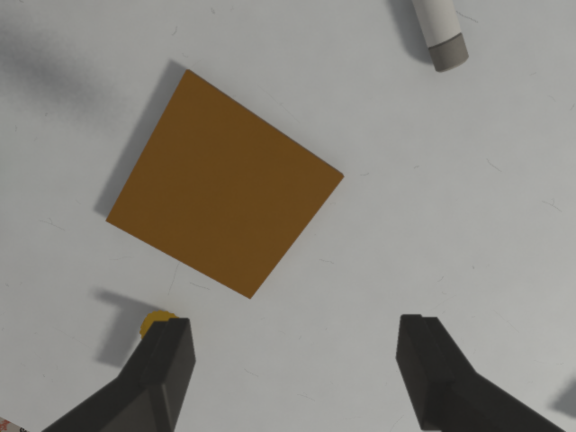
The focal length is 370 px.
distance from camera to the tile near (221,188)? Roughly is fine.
19 cm
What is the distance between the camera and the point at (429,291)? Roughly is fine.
22 cm
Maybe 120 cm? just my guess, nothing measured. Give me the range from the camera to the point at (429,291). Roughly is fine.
22 cm
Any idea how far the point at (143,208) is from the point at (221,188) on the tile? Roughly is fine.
4 cm
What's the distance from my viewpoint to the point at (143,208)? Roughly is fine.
19 cm
